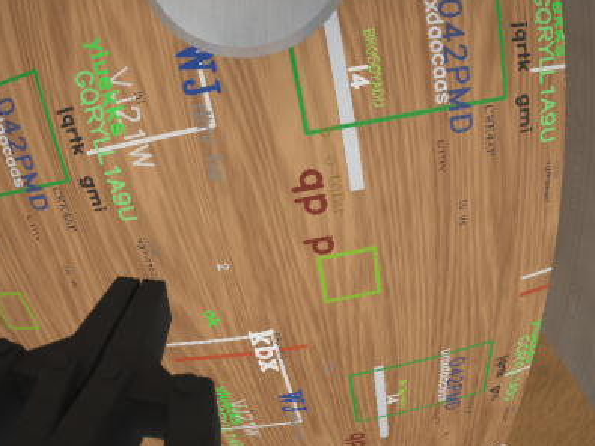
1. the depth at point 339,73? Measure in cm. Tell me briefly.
Approximately 23.3cm.
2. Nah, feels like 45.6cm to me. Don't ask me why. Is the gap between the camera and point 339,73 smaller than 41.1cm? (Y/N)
Y
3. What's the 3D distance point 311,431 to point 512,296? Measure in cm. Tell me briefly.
Roughly 24.4cm in a straight line.
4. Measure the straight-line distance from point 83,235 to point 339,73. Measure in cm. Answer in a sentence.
The distance is about 21.8cm.
